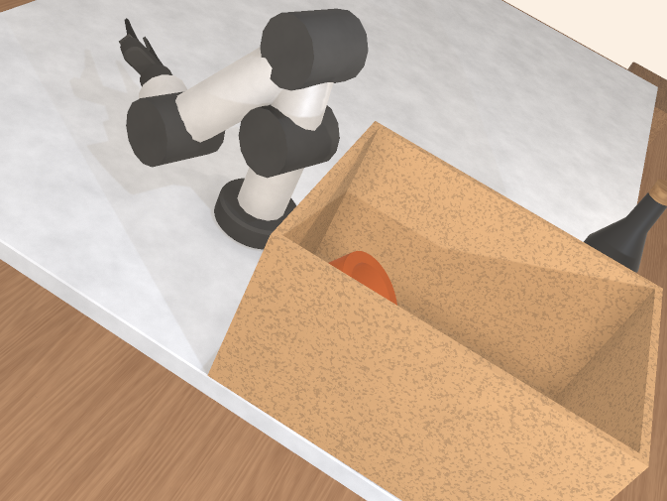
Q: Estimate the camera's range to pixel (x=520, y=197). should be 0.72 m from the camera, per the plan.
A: Maybe 1.435 m.
